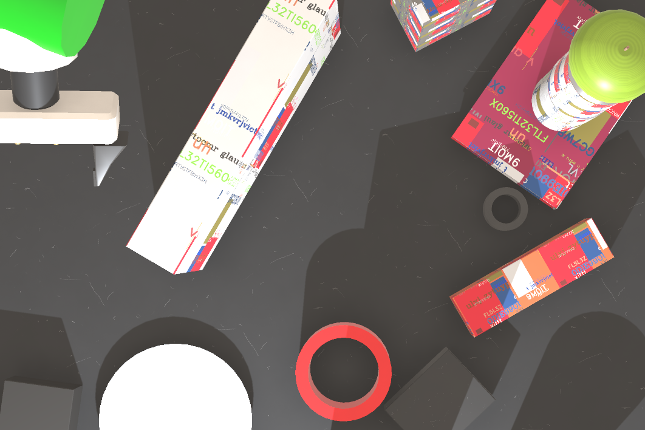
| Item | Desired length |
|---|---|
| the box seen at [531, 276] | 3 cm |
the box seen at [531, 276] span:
18 cm
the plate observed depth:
128 cm
